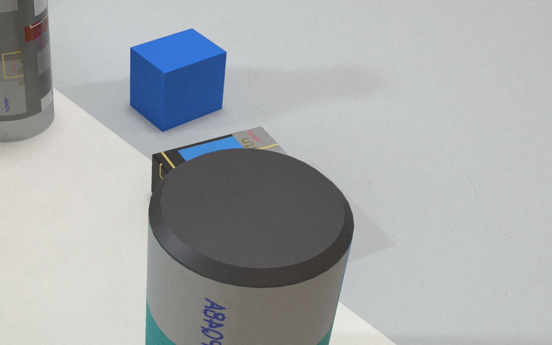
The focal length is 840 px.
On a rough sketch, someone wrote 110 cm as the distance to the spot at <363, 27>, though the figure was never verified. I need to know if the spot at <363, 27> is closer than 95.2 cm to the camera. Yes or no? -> yes
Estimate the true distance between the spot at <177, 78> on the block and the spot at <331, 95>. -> about 12 cm
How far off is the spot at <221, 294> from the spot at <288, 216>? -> about 3.8 cm
